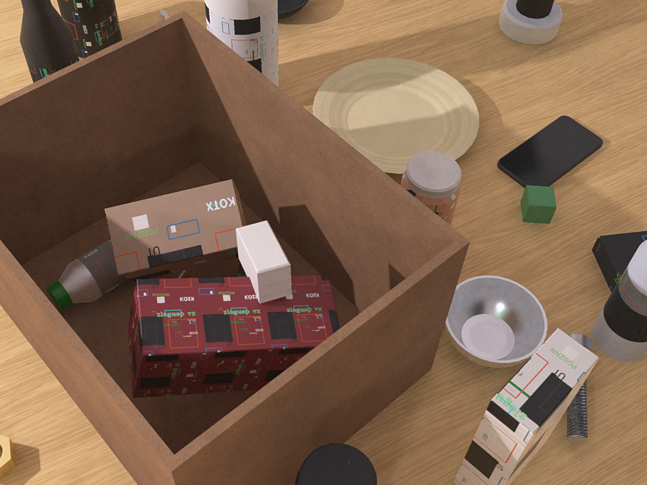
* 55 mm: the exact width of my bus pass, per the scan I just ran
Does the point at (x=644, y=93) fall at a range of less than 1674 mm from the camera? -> yes
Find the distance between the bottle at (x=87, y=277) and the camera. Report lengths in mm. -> 830 mm
